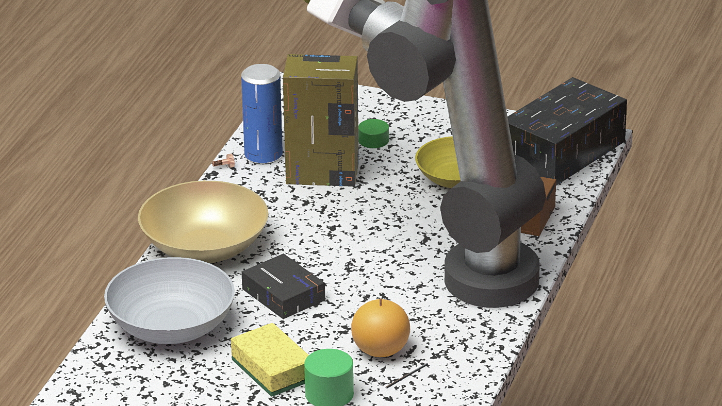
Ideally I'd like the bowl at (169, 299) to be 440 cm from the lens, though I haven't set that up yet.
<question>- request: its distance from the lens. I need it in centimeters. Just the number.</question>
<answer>347</answer>
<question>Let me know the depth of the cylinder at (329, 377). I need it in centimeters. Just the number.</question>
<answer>325</answer>
